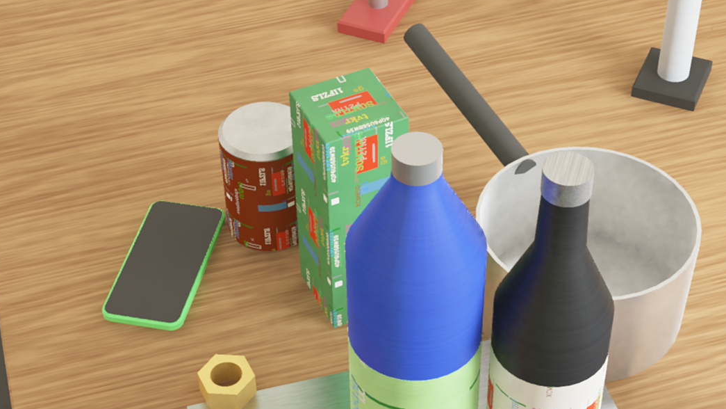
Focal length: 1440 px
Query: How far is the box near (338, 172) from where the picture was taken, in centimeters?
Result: About 104.5 centimeters
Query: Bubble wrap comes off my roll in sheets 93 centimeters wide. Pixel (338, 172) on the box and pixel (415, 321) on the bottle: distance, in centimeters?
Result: About 20.1 centimeters
